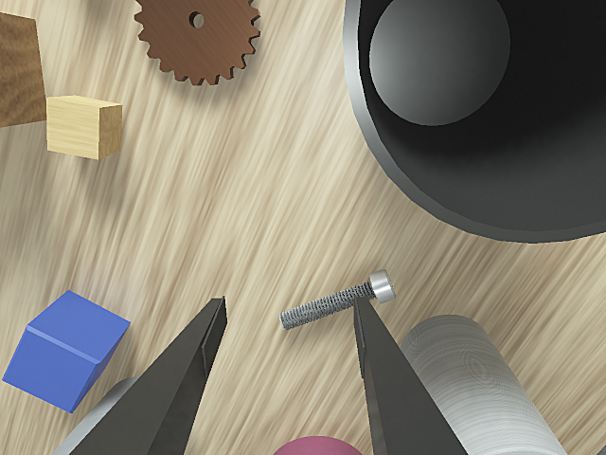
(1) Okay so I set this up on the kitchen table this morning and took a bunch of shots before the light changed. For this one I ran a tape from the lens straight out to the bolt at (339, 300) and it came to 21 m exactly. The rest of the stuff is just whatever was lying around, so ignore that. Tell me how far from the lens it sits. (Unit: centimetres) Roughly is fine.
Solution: That 21 m doesn't fit this picture. I'd estimate 21cm.
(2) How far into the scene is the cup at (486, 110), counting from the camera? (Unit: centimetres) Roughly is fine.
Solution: 18cm
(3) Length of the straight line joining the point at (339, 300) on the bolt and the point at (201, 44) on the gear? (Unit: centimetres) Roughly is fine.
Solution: 13cm
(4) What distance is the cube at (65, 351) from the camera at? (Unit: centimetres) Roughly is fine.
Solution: 19cm
